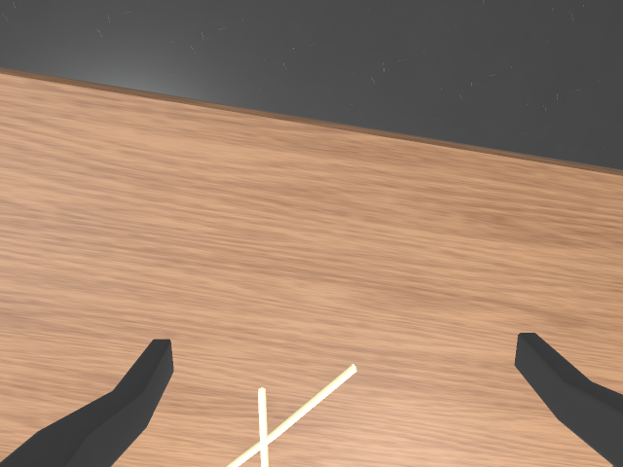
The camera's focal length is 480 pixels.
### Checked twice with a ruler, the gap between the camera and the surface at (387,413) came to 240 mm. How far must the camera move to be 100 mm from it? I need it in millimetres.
That comes to 140 mm.

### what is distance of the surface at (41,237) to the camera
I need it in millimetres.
The depth is 214 mm.

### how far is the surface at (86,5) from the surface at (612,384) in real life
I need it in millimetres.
I get 869 mm.

